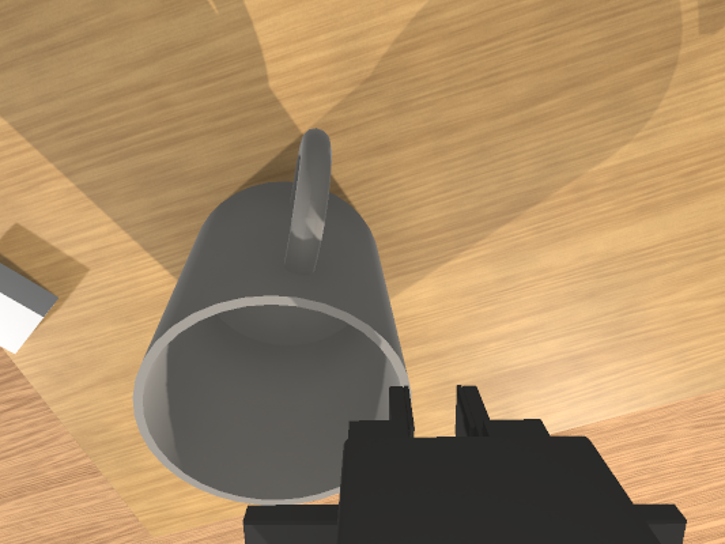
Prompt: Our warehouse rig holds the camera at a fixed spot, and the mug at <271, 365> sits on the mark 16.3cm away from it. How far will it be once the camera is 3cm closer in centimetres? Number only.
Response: 13.3

